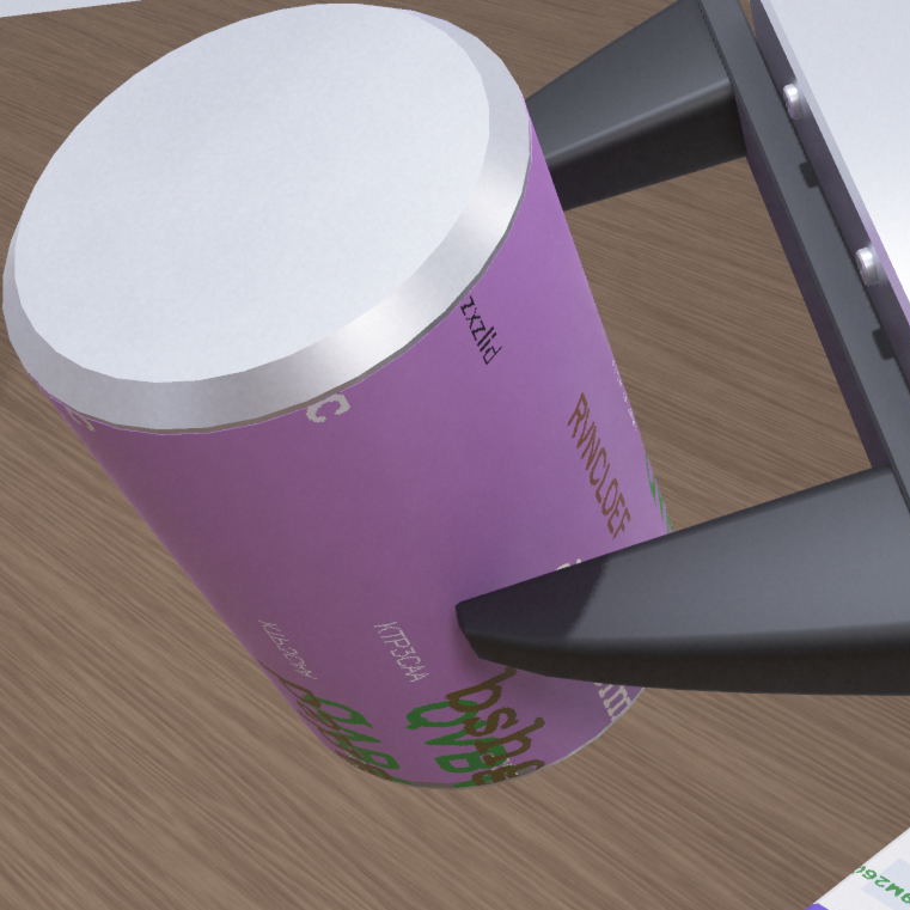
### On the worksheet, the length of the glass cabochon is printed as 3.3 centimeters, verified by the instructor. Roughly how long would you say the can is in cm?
12.5 centimeters

